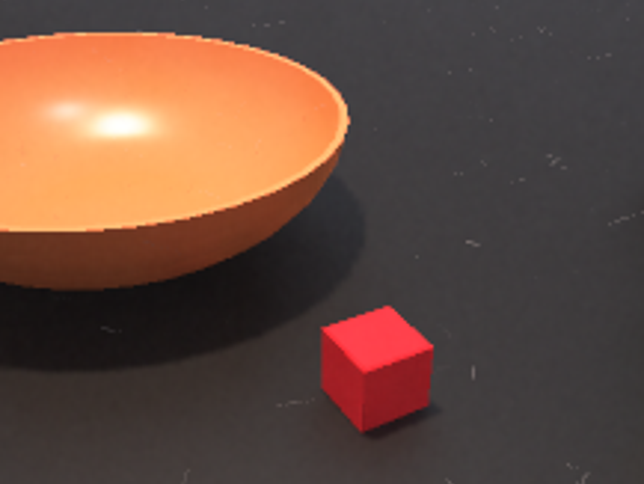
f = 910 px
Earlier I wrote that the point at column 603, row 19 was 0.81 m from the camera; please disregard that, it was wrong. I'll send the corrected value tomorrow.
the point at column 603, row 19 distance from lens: 0.644 m
